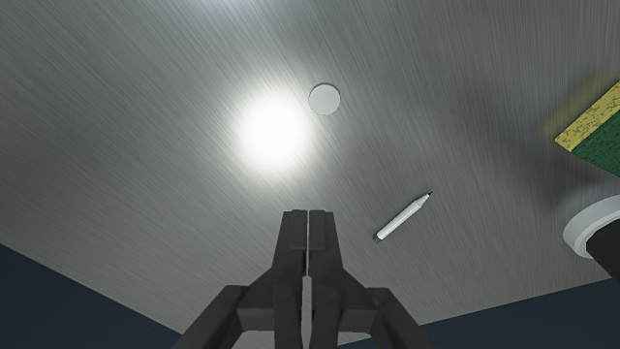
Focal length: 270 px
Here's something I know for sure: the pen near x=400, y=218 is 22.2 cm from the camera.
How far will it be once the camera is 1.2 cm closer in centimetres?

21

